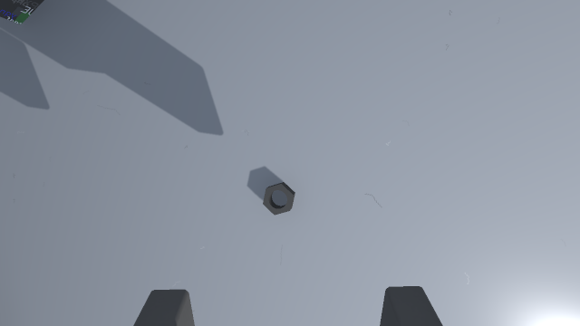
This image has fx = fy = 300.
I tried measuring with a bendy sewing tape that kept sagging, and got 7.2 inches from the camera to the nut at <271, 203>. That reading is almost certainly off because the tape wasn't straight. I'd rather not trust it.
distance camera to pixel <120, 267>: 6.3 inches
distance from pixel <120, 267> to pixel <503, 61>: 8 inches
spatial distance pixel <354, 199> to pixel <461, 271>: 2.2 inches
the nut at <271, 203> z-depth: 5.5 inches
